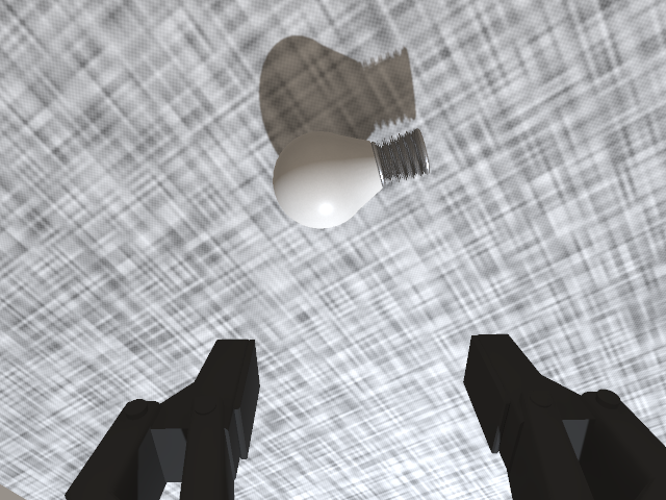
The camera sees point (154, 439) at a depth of 92 mm.
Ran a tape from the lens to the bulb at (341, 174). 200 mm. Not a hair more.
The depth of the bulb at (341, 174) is 200 mm.
